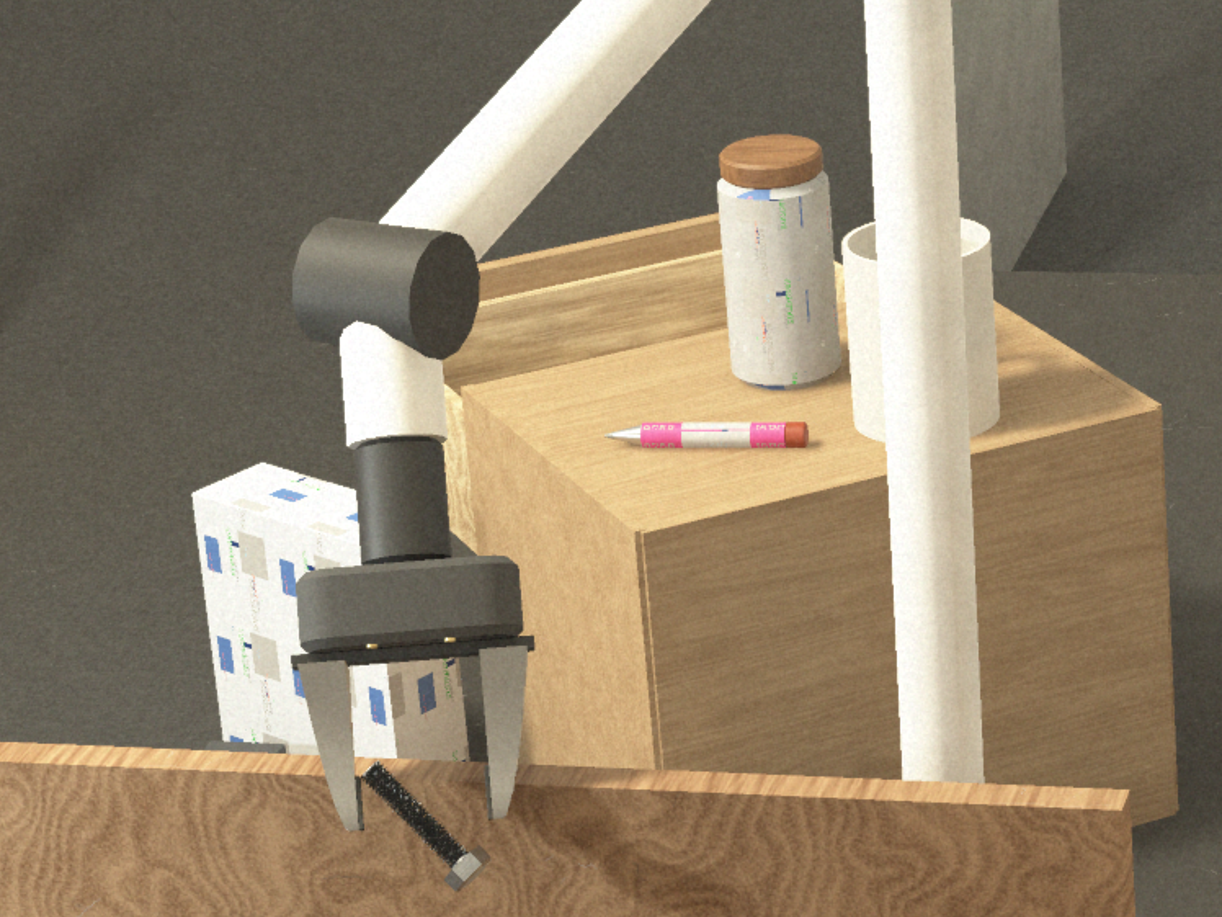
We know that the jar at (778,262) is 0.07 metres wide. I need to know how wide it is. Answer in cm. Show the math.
Physical span = 7.0 cm (given)
So the width is 7.0 cm.
